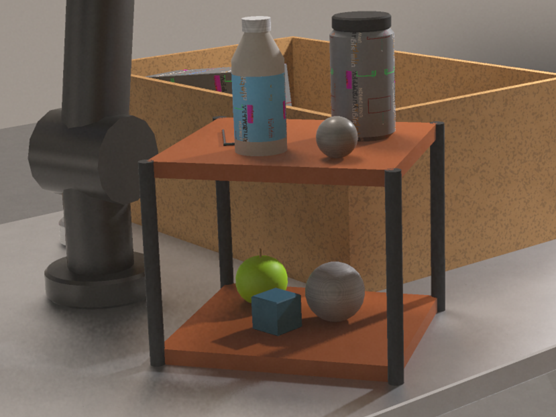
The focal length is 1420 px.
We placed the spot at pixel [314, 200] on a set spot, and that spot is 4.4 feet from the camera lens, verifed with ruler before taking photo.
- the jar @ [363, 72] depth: 3.8 feet
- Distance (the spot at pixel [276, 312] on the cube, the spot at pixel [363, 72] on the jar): 0.7 feet
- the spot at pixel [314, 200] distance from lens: 4.4 feet
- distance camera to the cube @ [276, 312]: 3.9 feet
